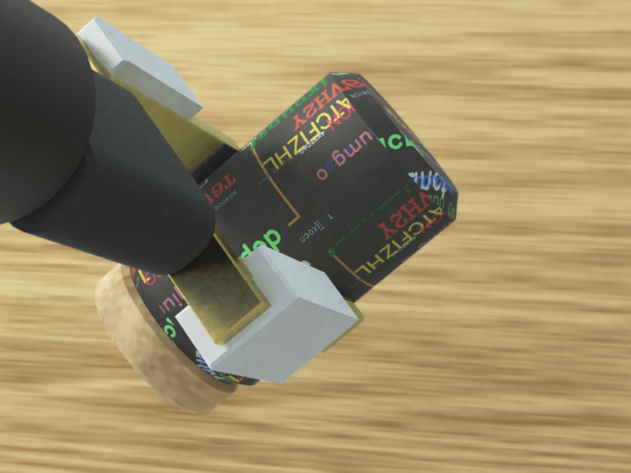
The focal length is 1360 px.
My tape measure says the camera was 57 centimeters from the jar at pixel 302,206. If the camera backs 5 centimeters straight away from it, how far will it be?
62 centimeters
